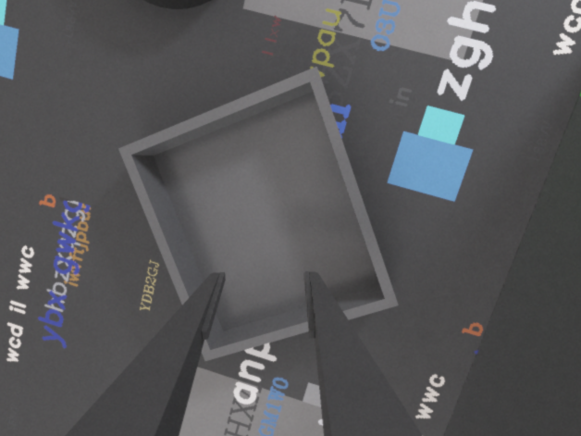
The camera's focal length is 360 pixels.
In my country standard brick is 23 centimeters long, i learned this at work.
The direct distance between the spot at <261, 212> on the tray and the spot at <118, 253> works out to 12.6 centimeters.
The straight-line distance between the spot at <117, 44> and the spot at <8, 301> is 23.8 centimeters.
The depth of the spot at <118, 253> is 29.8 centimeters.
